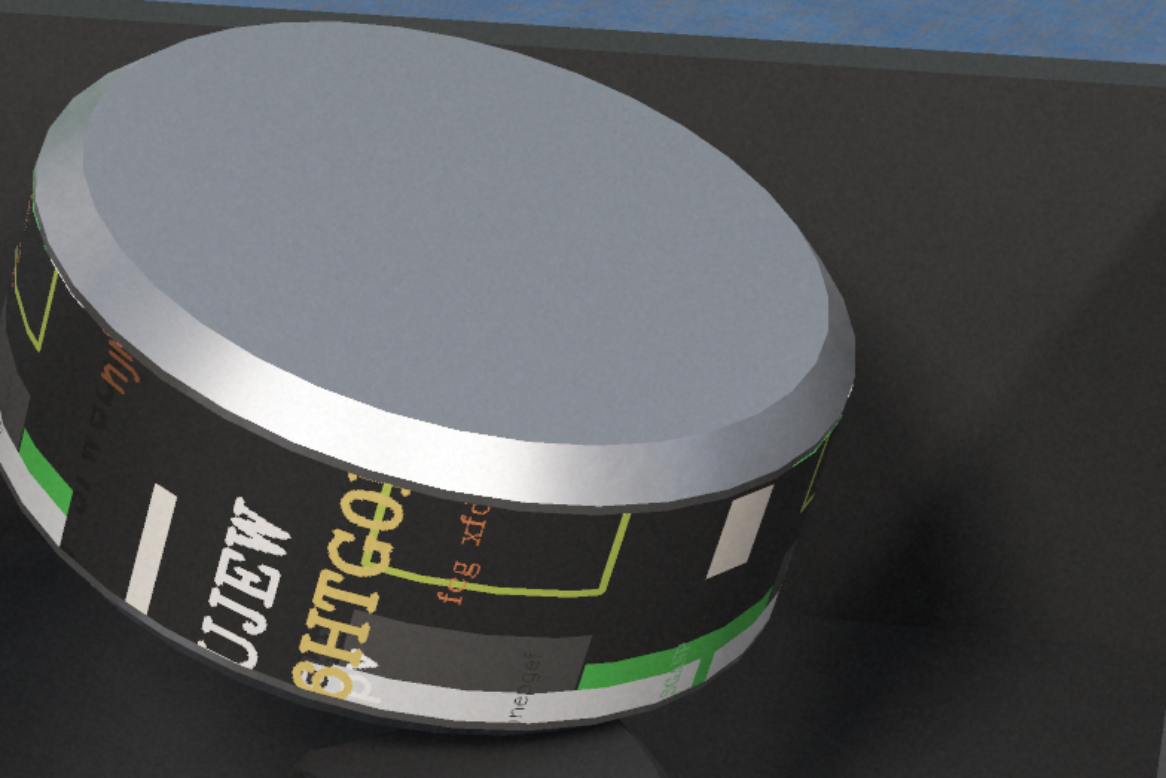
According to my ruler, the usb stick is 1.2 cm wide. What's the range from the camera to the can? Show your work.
Real span ~ 8.2 cm
Edges: (18, 241), (805, 517)
Span in the image = sqrt((805 - 18)**2 + (517 - 241)**2) = 834 px
Focal length ~ 4070 px
Depth = focal length * real span / span in the image = 4070 * 8.2 / 834 = 40.0 cm
